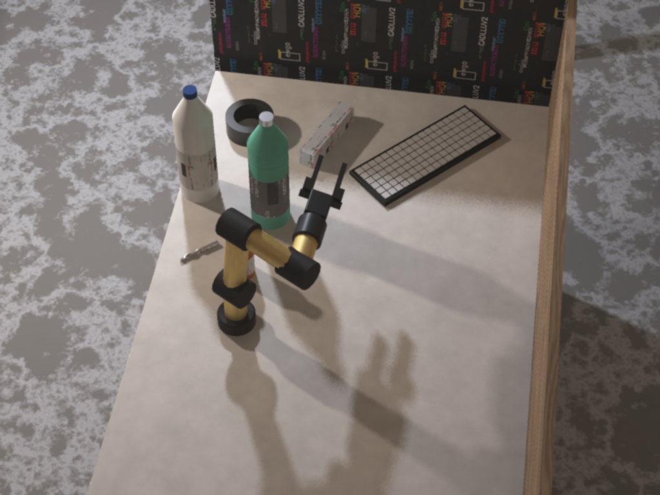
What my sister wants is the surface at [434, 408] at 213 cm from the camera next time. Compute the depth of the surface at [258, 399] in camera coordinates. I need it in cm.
269 cm.
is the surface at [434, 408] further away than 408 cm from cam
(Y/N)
N.
